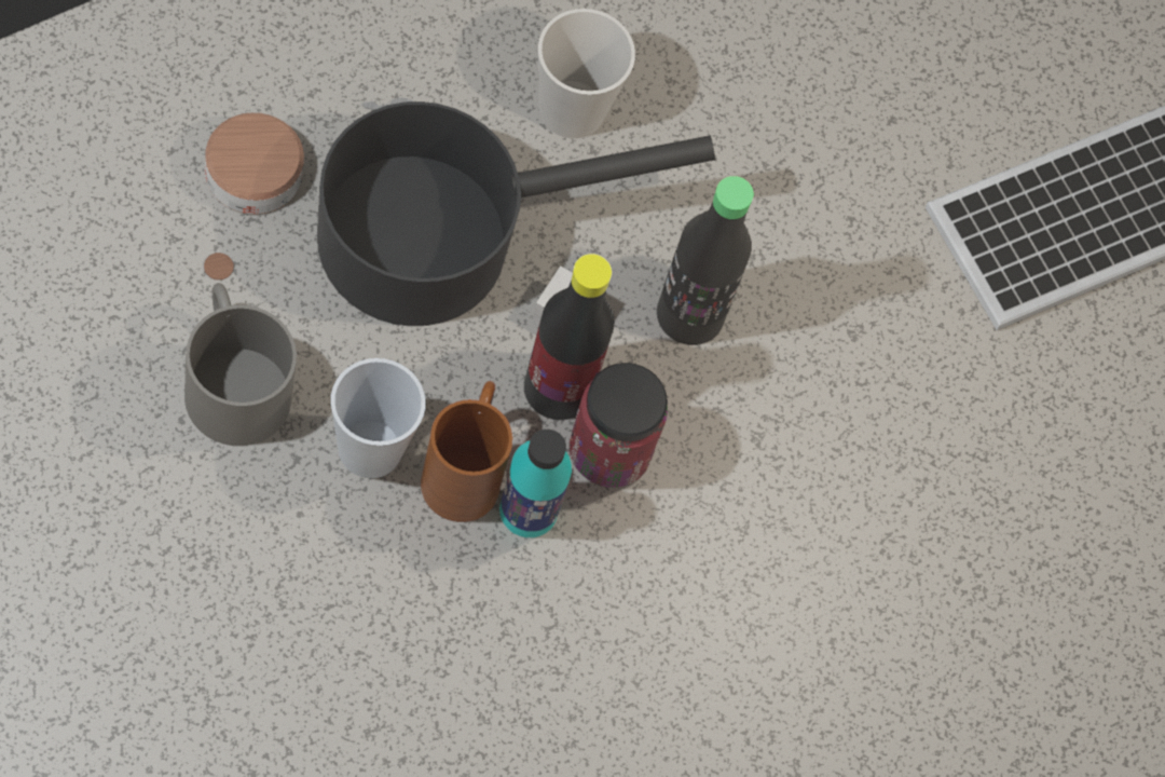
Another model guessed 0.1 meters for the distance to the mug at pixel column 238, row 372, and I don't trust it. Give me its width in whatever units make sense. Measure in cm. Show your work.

Distance from the camera ≈ 278.8 cm
Edges: (185, 359), (295, 372)
Size in the image = sqrt((295 - 185)^2 + (372 - 359)^2) = 111 px
Focal length ≈ 3320 px
Physical size = distance from the camera * size in the image / focal length = 278.8 * 111 / 3320 = 9.3 cm
